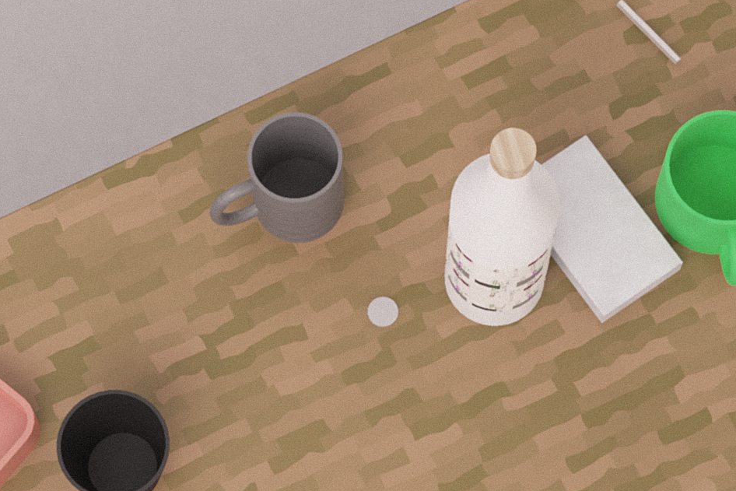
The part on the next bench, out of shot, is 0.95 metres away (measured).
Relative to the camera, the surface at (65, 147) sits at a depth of 2.9 metres.
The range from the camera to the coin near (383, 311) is 2.02 metres.
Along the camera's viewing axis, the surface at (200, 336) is 2.02 metres out.
